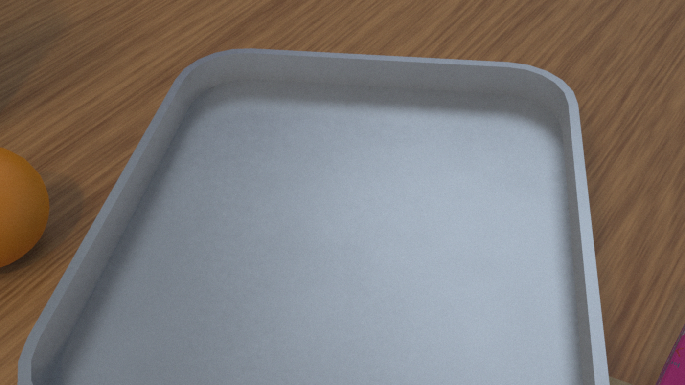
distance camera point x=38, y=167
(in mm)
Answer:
Somewhere near 394 millimeters.
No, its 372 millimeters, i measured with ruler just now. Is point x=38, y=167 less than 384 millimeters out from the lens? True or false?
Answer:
true
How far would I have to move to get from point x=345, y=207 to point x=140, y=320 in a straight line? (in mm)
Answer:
Straight line: 106 millimeters.
